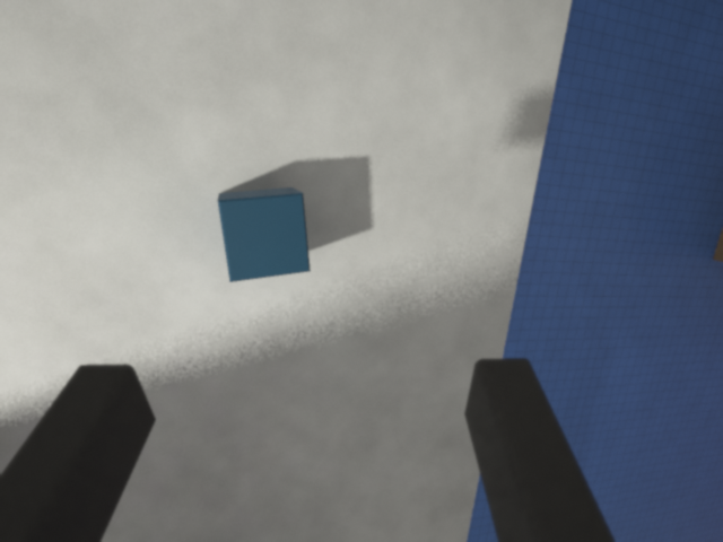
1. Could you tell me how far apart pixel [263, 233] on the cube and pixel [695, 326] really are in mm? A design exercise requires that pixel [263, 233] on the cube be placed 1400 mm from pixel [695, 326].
About 1635 mm
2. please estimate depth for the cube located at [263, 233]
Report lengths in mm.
About 189 mm
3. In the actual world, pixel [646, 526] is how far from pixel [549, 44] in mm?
About 1957 mm
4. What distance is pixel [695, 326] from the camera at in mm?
About 1365 mm
